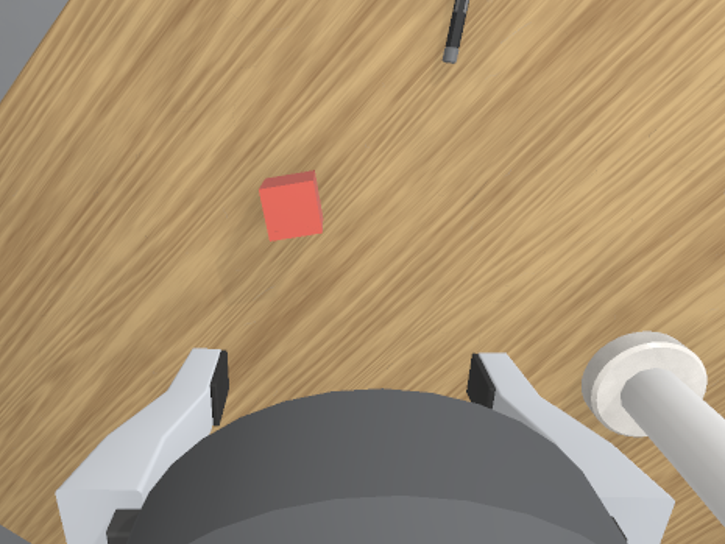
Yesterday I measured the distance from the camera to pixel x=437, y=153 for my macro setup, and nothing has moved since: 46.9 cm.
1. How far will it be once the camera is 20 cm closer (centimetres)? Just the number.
26.9
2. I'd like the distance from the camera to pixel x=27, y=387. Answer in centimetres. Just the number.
53.6
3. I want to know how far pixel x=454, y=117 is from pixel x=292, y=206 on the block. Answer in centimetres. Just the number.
16.7
